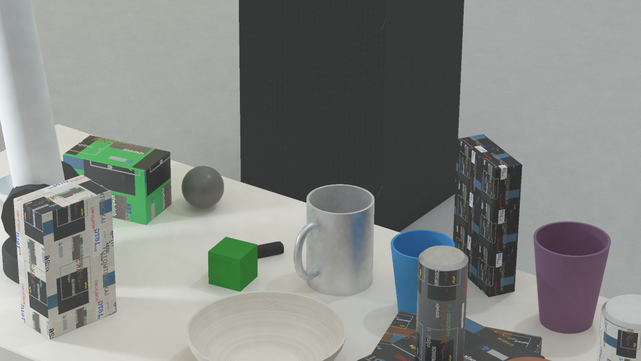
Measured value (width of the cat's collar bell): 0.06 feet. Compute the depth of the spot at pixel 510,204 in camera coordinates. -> 7.3 feet.
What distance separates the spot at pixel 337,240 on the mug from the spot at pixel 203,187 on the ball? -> 0.9 feet.
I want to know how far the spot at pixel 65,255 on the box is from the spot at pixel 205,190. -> 1.1 feet.
